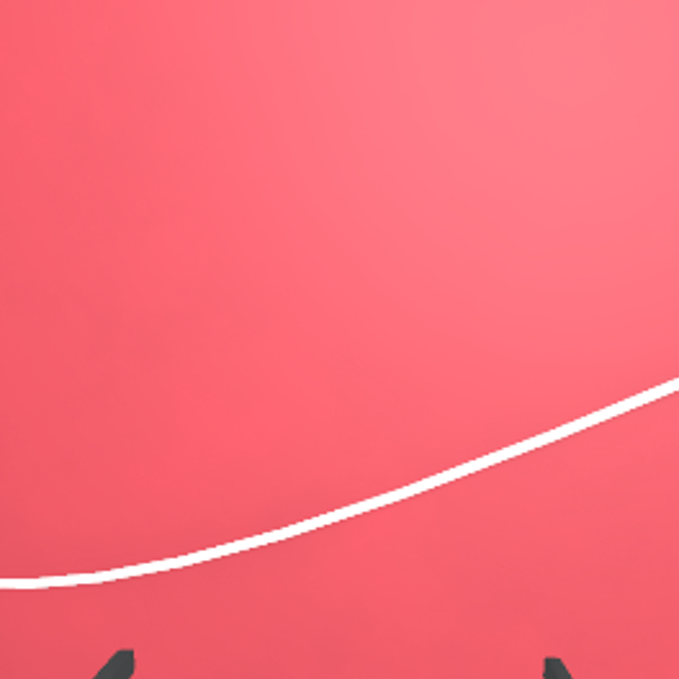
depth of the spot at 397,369 ~22.9 cm
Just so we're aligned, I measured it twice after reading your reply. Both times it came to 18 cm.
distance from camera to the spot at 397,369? 18 cm
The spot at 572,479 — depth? ~17.5 cm
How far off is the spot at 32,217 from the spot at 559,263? ~14.8 cm
